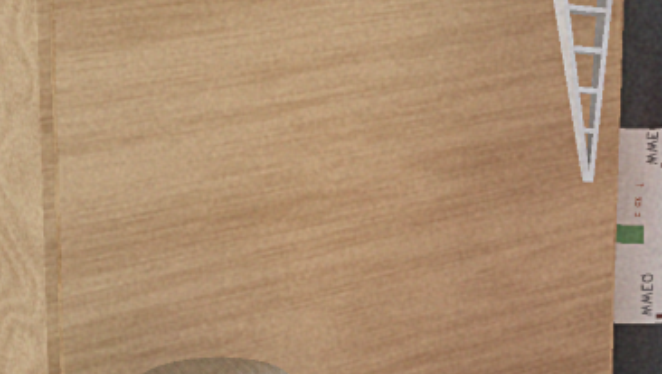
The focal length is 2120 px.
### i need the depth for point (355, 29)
Approximately 39.6 inches.

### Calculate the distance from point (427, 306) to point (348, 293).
Approximately 2.2 inches.

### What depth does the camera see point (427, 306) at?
Approximately 42.2 inches.

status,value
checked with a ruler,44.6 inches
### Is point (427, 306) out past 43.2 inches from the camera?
Yes.

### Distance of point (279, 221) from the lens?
Approximately 41.5 inches.

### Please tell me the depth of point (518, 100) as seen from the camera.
Approximately 45.2 inches.

